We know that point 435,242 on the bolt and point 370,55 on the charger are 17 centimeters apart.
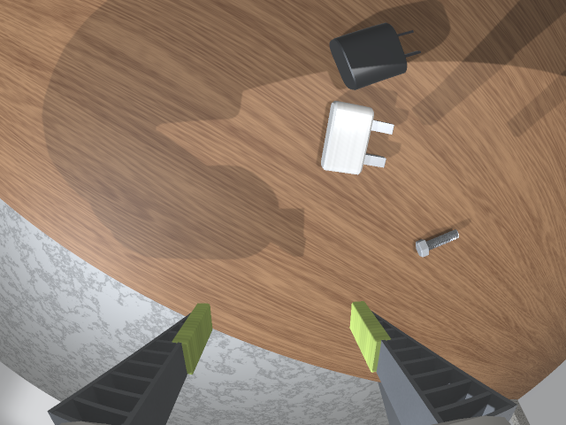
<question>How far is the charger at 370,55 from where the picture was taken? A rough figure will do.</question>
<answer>14 centimeters.</answer>
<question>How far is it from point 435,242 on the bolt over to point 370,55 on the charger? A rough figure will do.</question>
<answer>17 centimeters.</answer>
